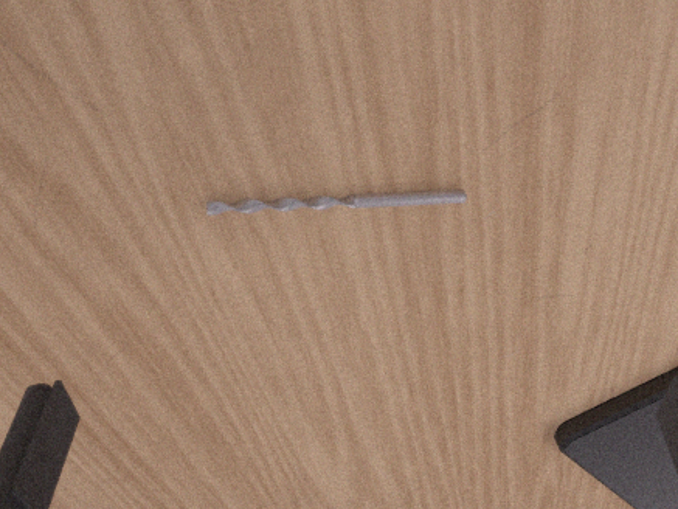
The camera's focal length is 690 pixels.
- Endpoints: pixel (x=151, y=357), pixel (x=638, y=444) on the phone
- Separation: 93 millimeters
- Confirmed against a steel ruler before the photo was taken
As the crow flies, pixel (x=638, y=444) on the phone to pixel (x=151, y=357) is 93 millimeters.
